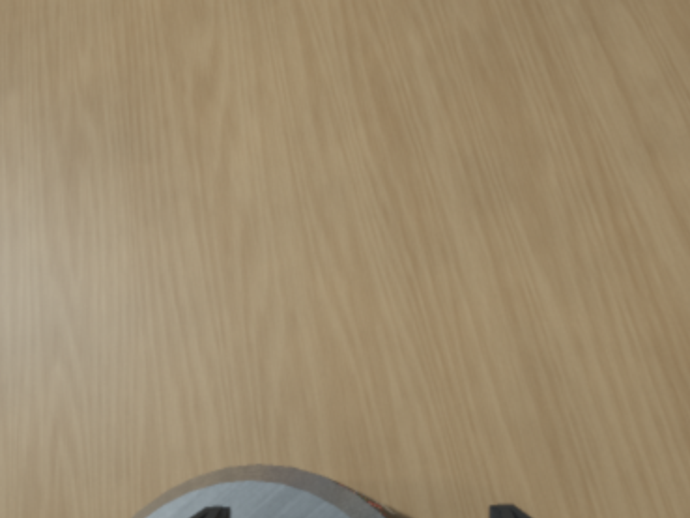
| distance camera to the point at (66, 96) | 26.3 centimeters |
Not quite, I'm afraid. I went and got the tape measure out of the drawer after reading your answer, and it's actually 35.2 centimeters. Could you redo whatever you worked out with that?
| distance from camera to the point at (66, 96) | 35.2 centimeters |
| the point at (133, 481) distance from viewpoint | 25.9 centimeters |
